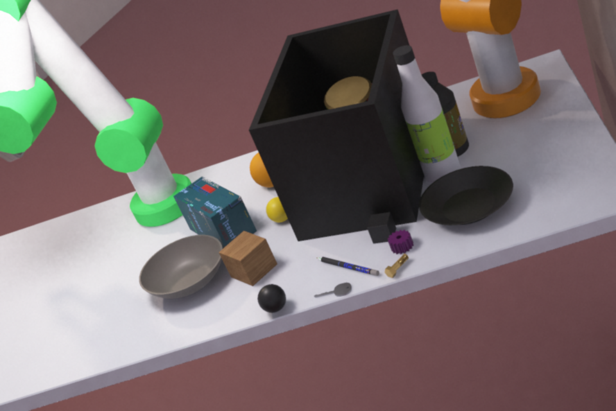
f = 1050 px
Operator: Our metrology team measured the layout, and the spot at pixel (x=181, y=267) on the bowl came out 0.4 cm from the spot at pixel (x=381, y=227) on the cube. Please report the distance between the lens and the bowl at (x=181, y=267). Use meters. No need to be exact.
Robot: 1.7 meters.
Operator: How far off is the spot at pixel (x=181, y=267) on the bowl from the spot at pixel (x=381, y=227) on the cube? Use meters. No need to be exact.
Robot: I think there's been a mix-up: it looks like 0.4 meters, not 0.4 cm.
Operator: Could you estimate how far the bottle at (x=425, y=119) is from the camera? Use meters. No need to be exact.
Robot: 1.6 meters.
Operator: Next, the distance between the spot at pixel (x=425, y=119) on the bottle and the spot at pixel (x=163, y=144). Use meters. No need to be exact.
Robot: 2.2 meters.
